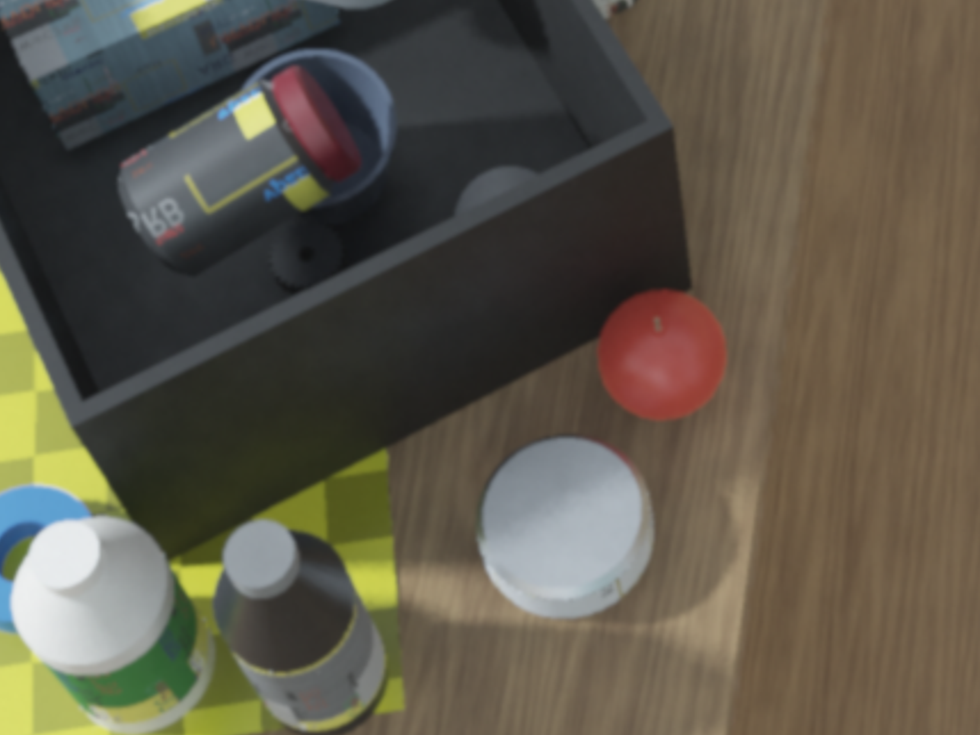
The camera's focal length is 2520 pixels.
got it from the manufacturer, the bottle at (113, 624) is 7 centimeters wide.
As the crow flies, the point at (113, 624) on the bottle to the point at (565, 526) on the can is 23 centimeters.
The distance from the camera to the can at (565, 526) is 131 centimeters.
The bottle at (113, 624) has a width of 7 centimeters.
